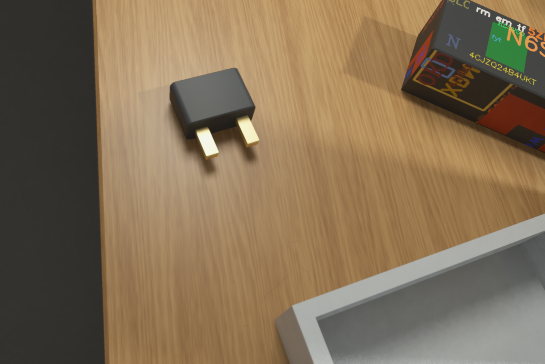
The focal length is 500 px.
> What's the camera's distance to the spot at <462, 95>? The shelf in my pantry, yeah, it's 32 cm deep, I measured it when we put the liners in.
about 28.4 cm
